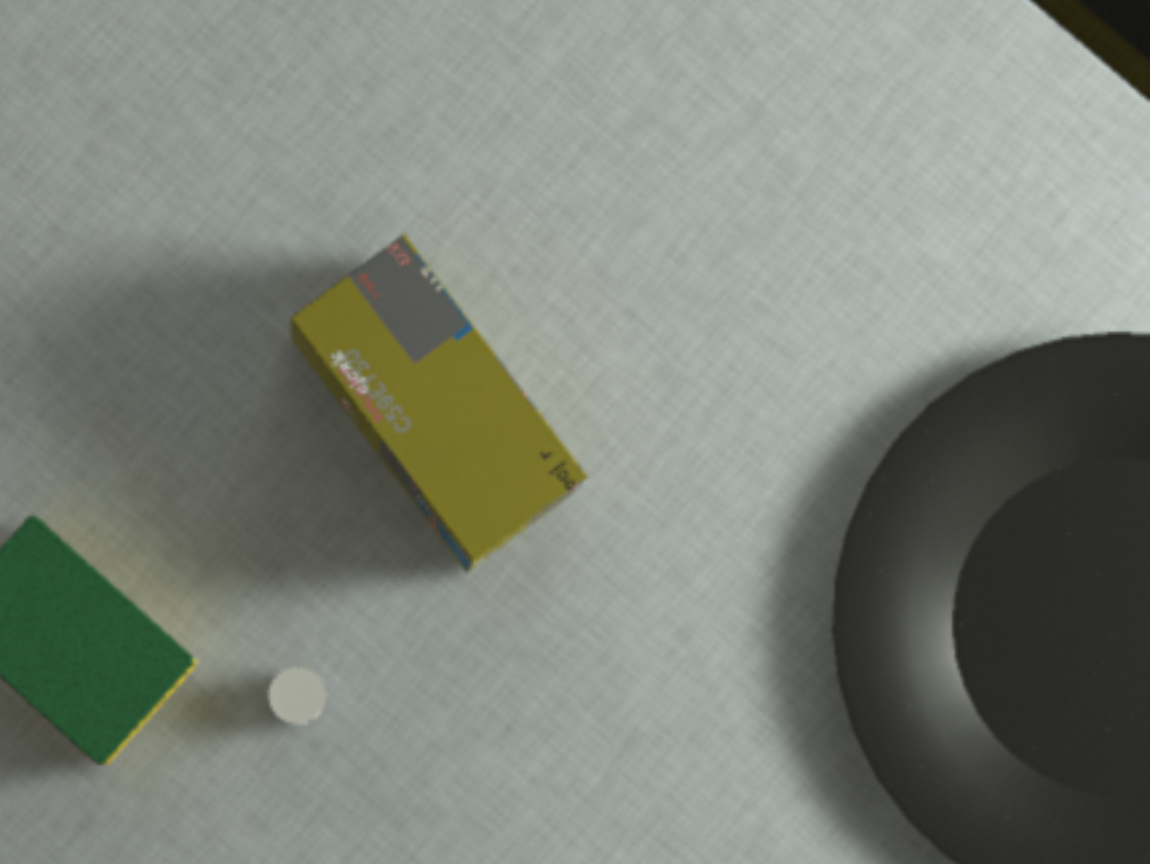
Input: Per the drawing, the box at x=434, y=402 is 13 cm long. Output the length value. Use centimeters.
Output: 13 cm
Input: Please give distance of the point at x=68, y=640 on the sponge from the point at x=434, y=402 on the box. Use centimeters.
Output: 19 cm
